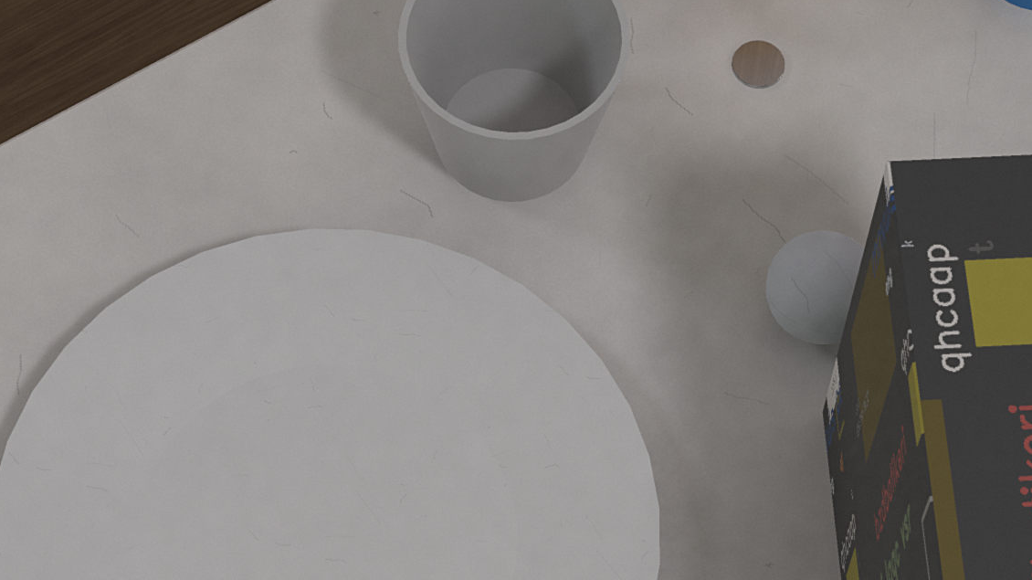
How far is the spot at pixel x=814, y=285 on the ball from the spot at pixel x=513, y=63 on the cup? 161 mm
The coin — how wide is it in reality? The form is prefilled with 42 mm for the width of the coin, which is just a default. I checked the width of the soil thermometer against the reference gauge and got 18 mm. 21 mm
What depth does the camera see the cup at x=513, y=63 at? 1217 mm
